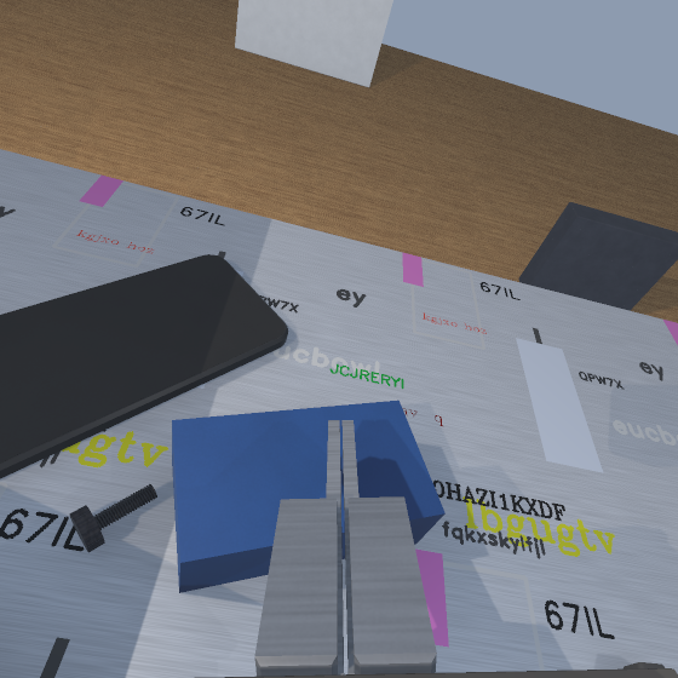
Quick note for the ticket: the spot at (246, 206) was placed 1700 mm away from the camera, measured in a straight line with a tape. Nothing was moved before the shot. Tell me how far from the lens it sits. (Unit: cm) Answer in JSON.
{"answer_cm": 170}
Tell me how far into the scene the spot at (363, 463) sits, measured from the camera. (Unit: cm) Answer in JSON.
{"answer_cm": 15.6}
